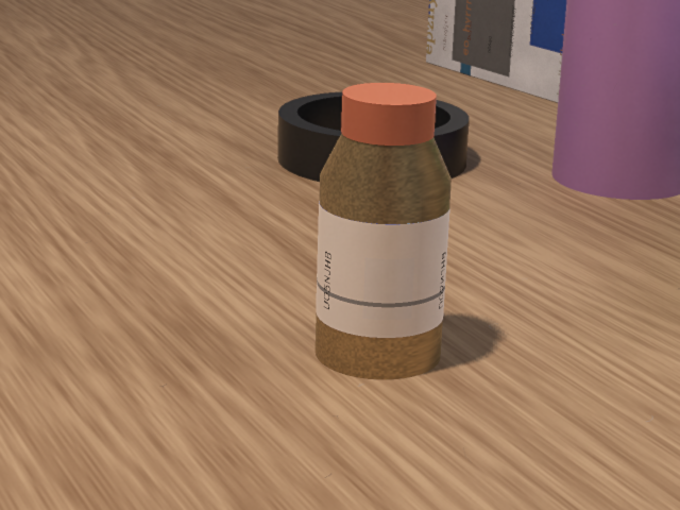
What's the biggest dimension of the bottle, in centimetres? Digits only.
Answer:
9.7
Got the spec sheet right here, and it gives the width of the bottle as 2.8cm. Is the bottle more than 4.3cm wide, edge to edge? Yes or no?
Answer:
no
